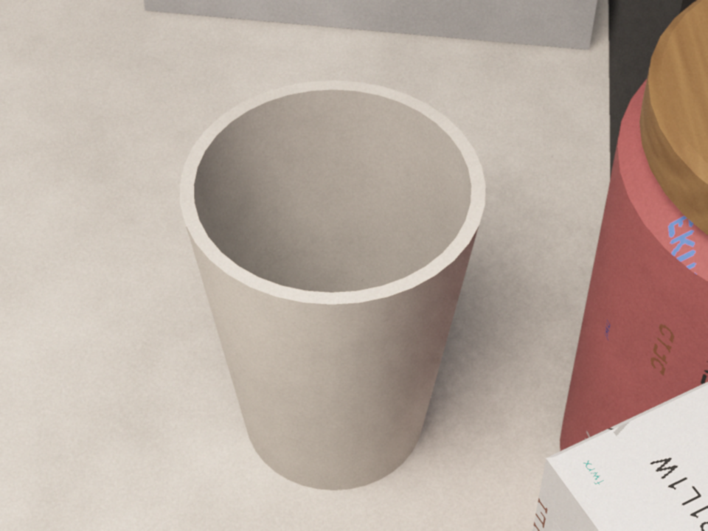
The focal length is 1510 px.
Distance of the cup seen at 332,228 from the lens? Approximately 0.371 m.
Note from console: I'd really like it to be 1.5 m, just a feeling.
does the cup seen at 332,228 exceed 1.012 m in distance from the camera No.
